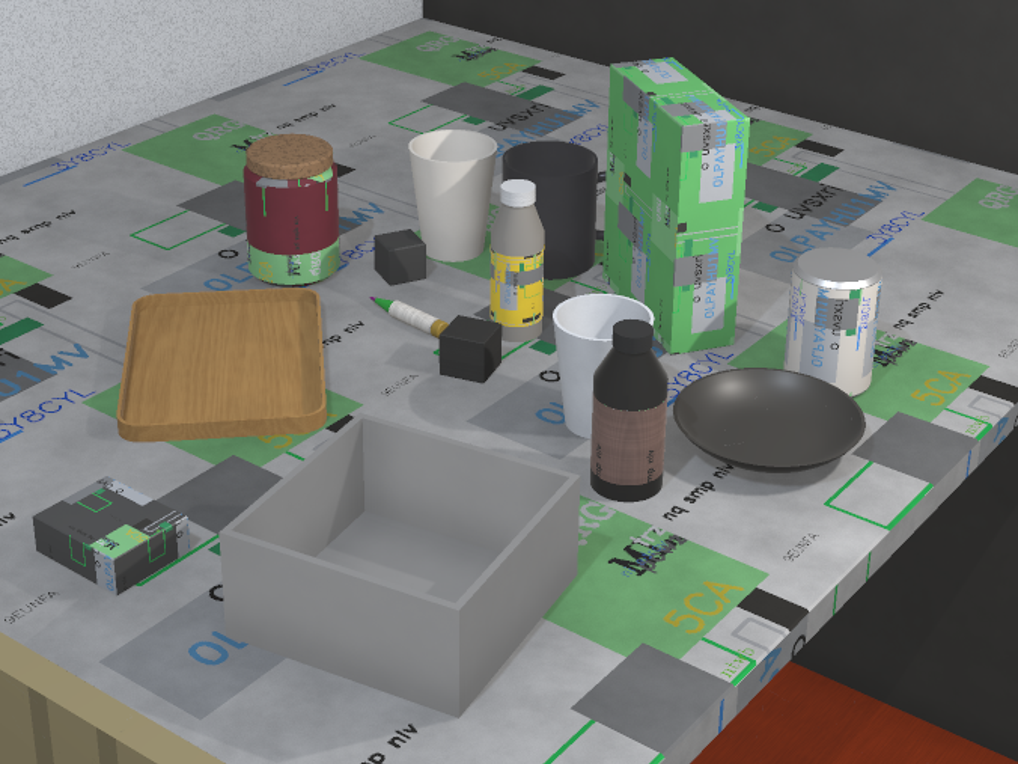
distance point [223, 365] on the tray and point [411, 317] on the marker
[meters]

Looks like 0.17 meters.

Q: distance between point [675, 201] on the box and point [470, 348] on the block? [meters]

About 0.21 meters.

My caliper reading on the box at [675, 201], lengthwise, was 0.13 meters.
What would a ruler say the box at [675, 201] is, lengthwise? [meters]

The stated value is 0.13 meters.

